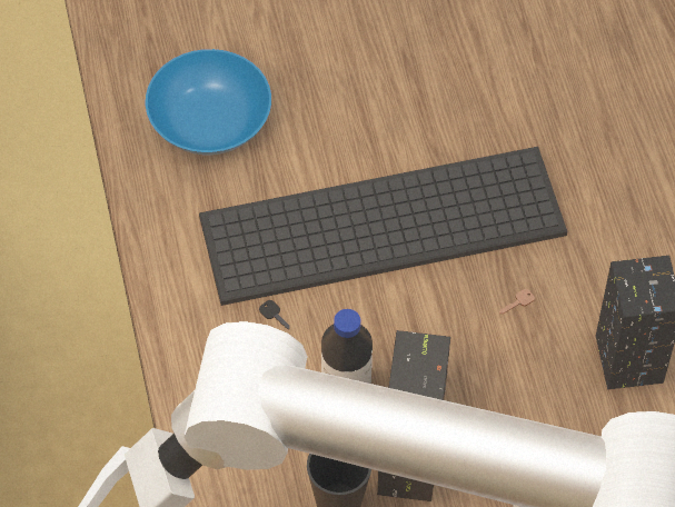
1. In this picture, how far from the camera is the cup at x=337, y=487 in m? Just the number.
2.59
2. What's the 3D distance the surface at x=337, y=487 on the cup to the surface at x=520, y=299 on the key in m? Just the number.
0.33
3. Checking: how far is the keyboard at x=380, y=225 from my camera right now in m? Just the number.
2.76
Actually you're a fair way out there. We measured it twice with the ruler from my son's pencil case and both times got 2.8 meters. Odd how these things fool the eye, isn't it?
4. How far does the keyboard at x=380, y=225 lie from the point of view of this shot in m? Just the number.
2.8
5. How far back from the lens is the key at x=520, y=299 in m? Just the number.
2.76
